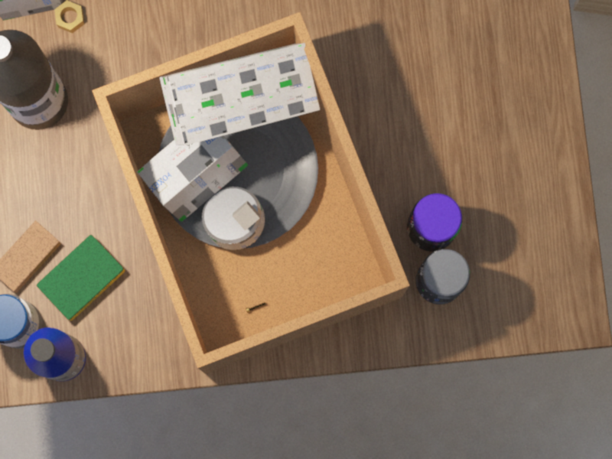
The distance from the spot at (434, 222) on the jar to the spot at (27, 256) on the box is 0.58 meters.
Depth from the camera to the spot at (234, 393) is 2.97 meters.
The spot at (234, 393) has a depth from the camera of 2.97 meters.
